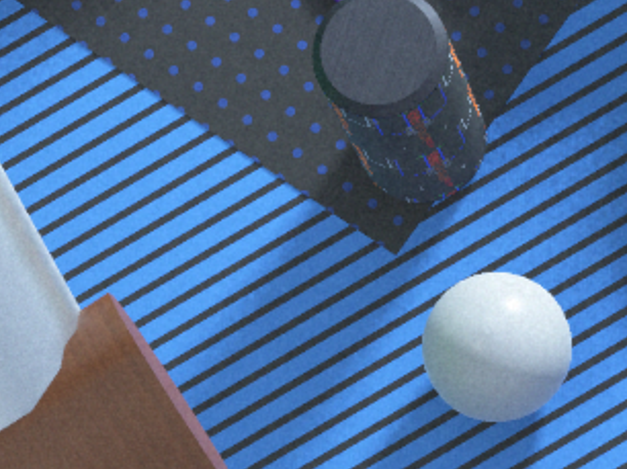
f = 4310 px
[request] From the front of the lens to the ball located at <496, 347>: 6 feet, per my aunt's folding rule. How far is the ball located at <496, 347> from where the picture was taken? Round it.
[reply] It's 6 feet away.
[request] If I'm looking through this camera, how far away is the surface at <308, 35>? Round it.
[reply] 6 feet.
